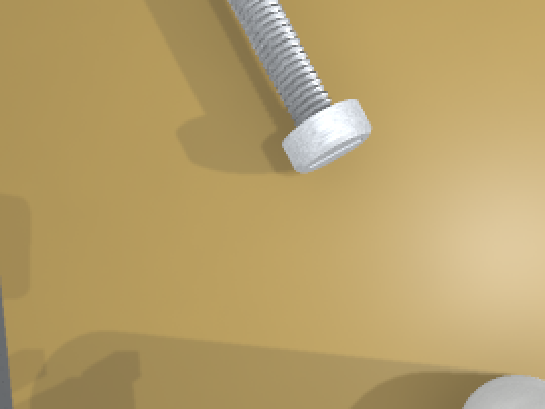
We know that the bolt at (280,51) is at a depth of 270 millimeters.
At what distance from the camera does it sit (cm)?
27
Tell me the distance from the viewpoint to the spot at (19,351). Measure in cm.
30.6
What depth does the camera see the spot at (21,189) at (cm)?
31.4
